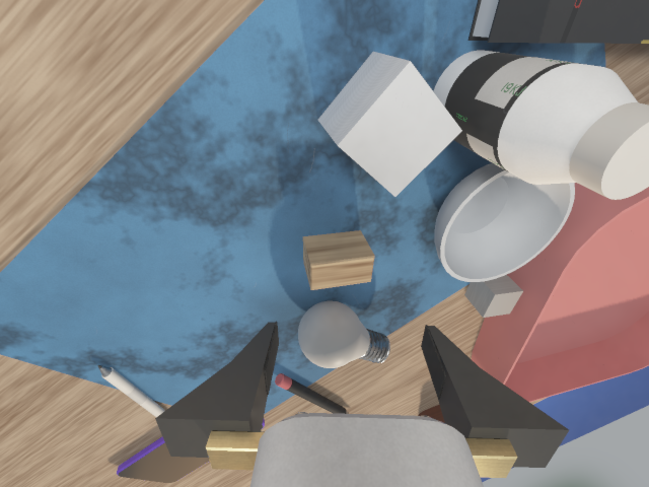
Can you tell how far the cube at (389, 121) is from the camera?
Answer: about 136 mm
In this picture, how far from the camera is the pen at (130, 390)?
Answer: about 259 mm
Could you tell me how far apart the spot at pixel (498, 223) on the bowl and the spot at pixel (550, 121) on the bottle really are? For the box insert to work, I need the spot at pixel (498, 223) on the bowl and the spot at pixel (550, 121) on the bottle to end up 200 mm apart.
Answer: about 140 mm
